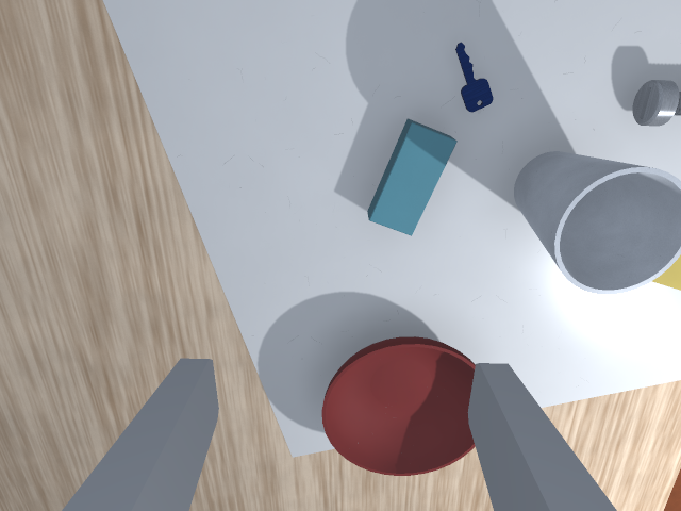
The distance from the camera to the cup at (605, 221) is 32.8 centimetres.
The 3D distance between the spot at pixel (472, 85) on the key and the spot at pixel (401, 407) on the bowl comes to 29.6 centimetres.
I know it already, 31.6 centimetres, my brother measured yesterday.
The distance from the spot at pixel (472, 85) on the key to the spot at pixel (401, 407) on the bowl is 31.6 centimetres.
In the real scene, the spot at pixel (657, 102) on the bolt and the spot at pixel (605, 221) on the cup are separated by 9 centimetres, point to point.
